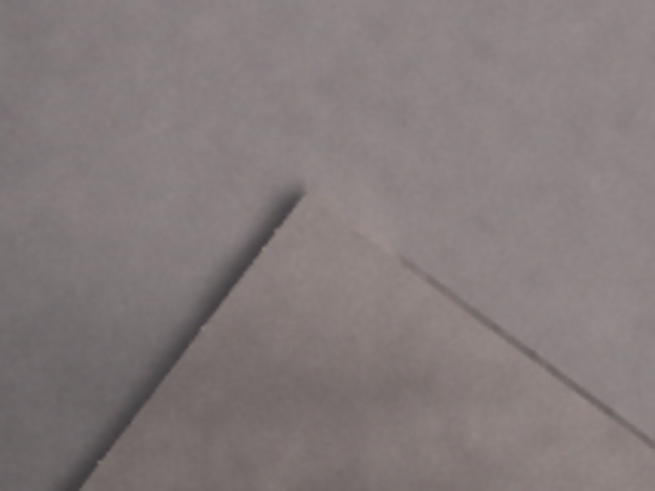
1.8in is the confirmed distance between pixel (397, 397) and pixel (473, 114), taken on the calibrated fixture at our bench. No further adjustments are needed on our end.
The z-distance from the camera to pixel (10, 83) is 6.3in.
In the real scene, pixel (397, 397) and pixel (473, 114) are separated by 1.8in, point to point.
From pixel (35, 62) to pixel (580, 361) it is 3.6in.
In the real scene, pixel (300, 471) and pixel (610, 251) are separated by 2.4in, point to point.
